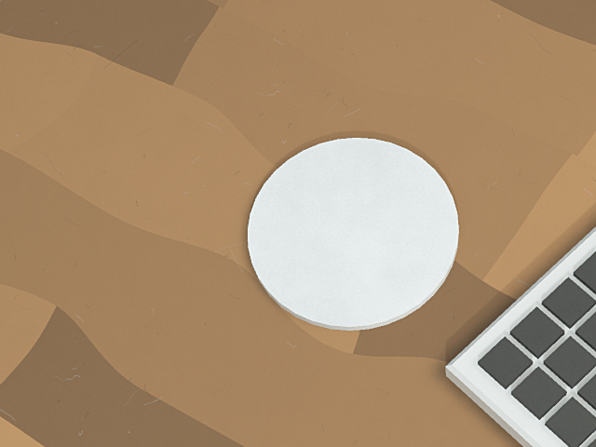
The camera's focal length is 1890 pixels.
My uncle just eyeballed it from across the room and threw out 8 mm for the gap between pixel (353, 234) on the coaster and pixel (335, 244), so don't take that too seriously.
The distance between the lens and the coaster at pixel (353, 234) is 825 mm.
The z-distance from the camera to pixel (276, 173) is 843 mm.
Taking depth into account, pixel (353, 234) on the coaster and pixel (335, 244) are 9 mm apart.
